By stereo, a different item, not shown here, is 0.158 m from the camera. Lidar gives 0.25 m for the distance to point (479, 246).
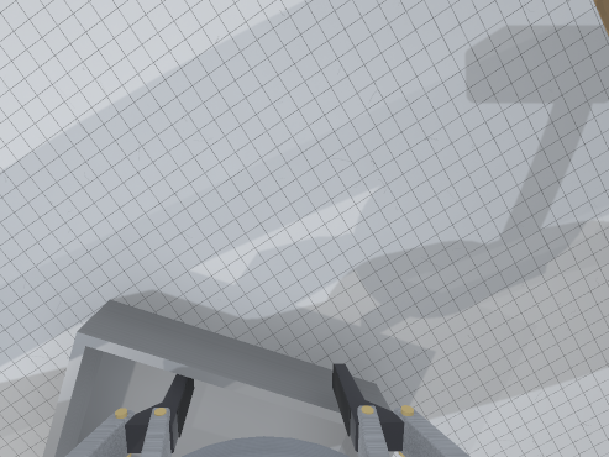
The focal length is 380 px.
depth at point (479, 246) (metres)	0.25
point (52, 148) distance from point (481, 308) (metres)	0.277
